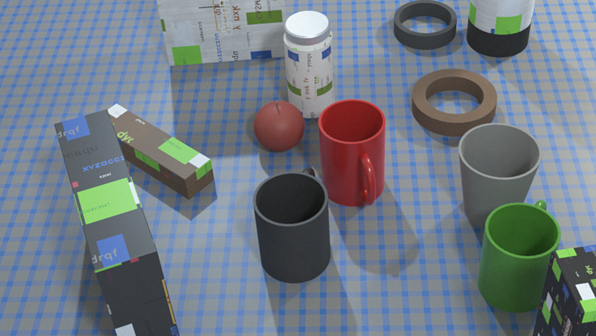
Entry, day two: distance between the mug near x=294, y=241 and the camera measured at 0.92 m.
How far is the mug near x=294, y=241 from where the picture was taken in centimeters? 92 centimetres
